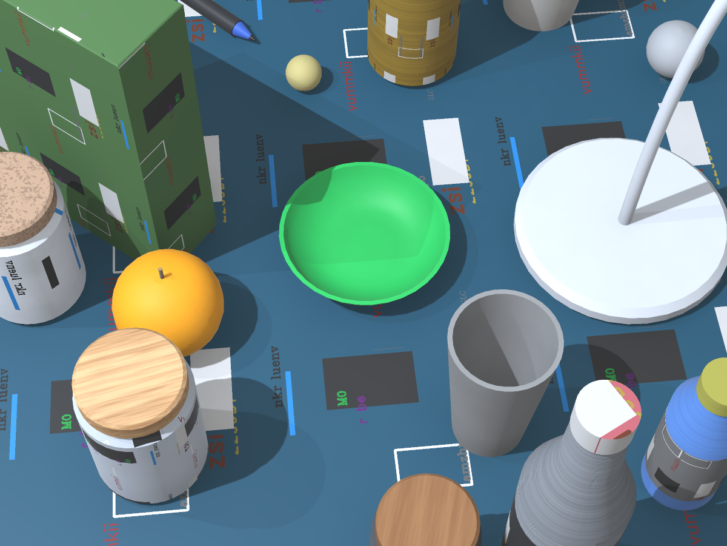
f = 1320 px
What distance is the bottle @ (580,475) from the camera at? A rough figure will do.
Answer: 25 in.
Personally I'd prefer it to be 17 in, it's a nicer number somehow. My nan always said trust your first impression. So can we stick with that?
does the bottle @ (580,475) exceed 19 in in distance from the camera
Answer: Yep.
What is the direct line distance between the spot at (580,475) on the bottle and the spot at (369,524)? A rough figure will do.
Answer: 9 in.
